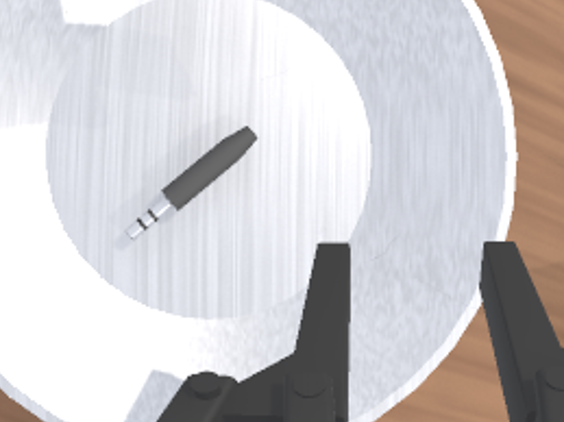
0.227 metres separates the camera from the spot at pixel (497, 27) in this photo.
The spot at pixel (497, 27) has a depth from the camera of 0.227 metres.
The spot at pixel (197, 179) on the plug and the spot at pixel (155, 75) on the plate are 0.034 metres apart.
